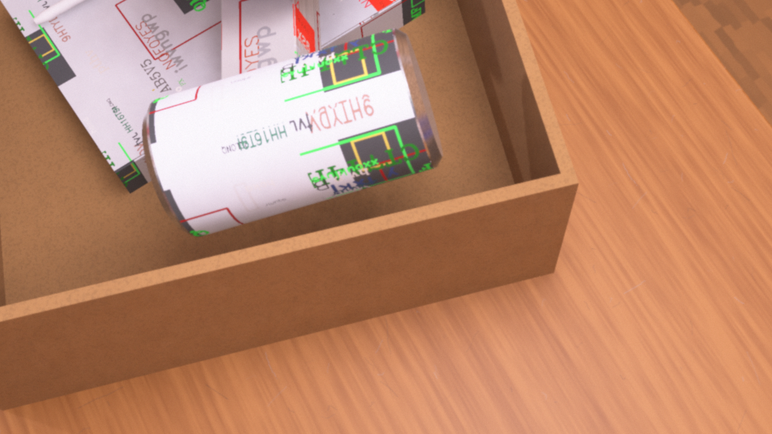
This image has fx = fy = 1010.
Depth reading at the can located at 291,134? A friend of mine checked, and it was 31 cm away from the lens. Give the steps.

Depth = 31.0 cm (your figure)
So the depth is 31.0 cm.
